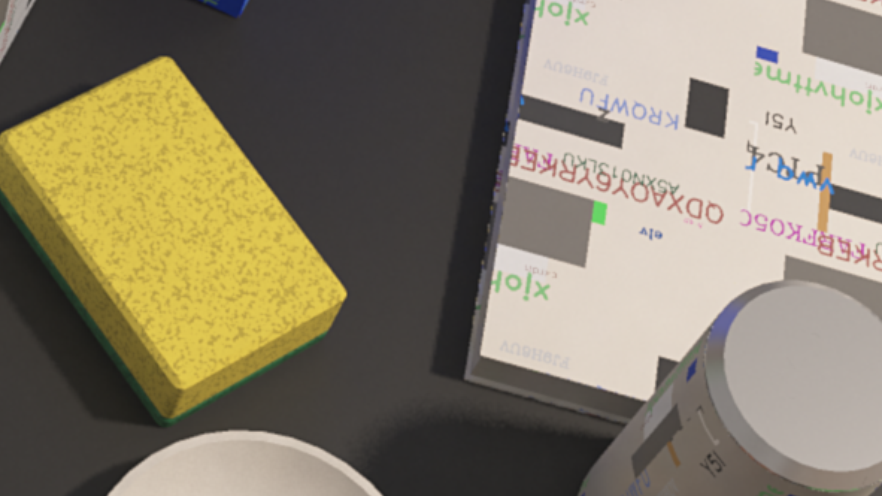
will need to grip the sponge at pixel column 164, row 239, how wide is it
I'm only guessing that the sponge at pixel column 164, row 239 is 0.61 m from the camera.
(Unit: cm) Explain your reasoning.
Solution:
Distance ~ 75.8 cm
Edge pixels: (70, 301), (254, 170)
Apparent size = sqrt((254 - 70)**2 + (301 - 170)**2) = 226 px
Focal length ~ 2360 px
Real size = distance * apparent size / focal length = 75.8 * 226 / 2360 = 7.3 cm
